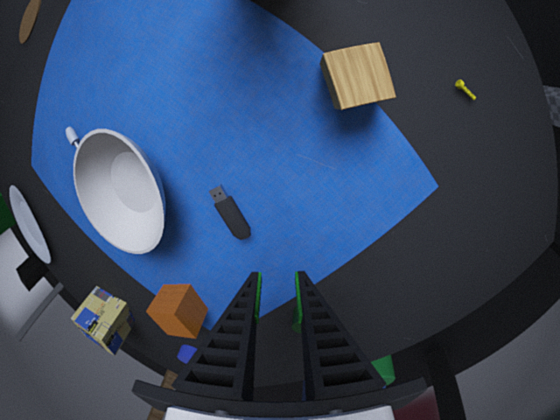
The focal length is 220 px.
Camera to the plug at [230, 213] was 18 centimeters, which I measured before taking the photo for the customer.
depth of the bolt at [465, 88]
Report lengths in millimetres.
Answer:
It's 111 millimetres away.
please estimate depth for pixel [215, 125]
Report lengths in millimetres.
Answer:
157 millimetres from the camera.
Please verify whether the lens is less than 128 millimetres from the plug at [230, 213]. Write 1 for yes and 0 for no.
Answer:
0
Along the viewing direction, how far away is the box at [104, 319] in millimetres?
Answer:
It's 265 millimetres away.
